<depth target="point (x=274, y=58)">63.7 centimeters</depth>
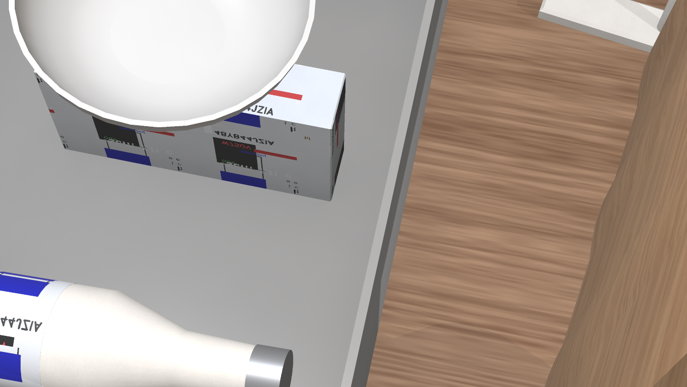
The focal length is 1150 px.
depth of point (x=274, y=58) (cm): 63.7
